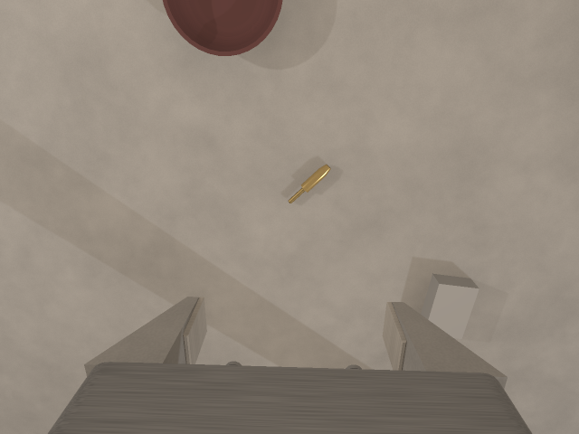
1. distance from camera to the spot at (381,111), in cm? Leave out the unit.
29.9
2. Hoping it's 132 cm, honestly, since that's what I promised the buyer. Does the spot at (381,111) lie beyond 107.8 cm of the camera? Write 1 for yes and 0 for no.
0
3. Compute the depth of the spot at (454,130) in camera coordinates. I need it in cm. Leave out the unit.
30.2
